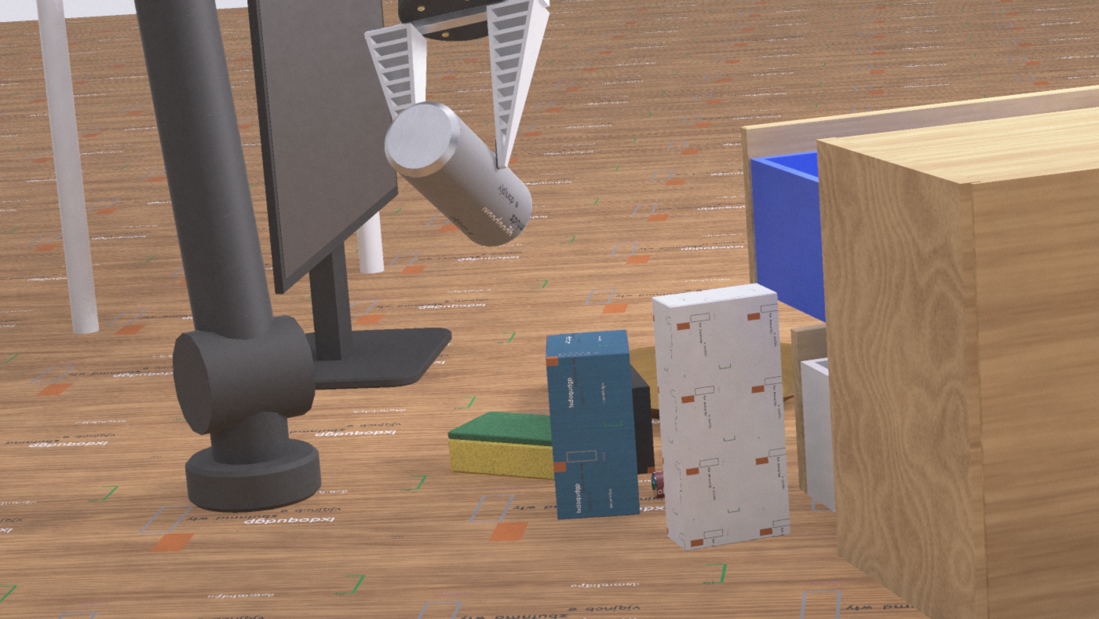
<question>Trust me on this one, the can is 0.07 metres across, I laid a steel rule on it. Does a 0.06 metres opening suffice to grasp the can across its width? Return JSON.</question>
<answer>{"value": false}</answer>
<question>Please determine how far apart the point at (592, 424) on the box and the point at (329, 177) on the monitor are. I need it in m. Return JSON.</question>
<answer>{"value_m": 0.83}</answer>
